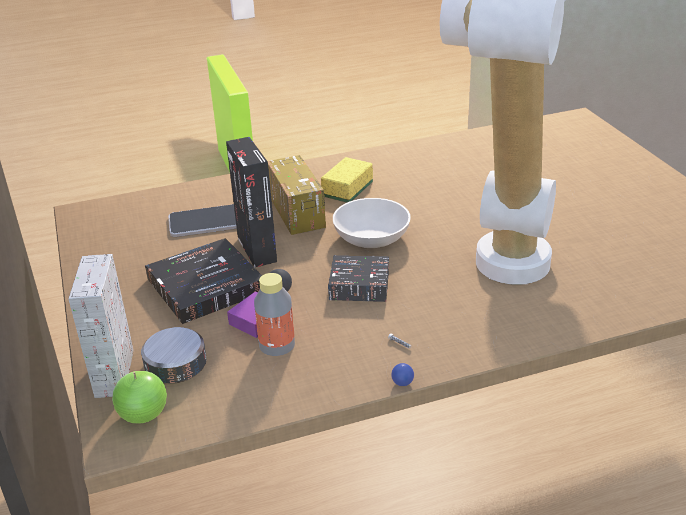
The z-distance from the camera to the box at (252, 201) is 1.305 meters.
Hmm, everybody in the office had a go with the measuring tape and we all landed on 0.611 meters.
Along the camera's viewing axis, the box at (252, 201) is 0.611 meters out.
